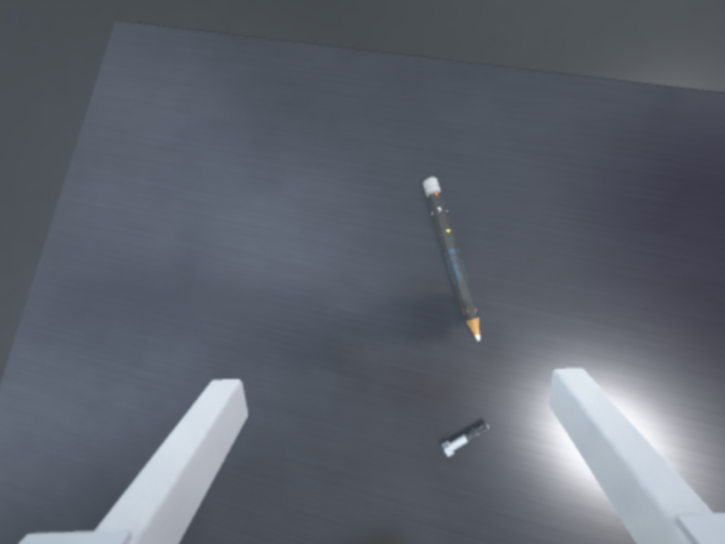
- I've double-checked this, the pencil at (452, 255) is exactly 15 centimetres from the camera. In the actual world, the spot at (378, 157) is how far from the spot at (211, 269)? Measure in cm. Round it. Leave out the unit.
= 10
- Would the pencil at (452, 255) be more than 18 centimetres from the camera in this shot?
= no
